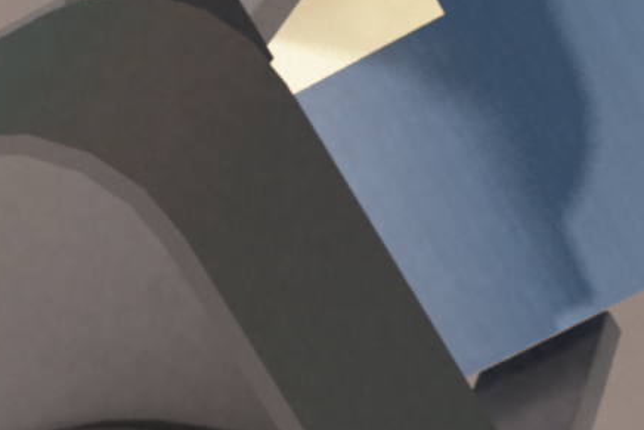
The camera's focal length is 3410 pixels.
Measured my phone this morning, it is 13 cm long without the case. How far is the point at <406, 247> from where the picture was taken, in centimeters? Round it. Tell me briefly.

Estimated at 46 cm.

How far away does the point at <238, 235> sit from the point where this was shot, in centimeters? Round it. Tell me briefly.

Around 33 cm.

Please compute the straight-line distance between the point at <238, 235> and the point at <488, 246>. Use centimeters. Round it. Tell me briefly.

approx 13 cm

